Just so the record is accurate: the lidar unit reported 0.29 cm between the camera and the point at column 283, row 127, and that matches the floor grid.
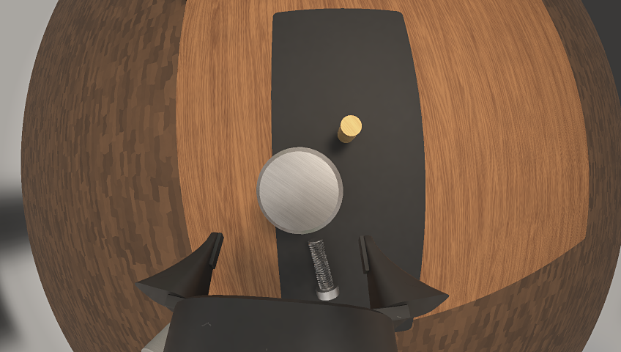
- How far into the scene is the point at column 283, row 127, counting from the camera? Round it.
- That 0.29 cm doesn't fit this picture. I'd estimate 0.29 m.
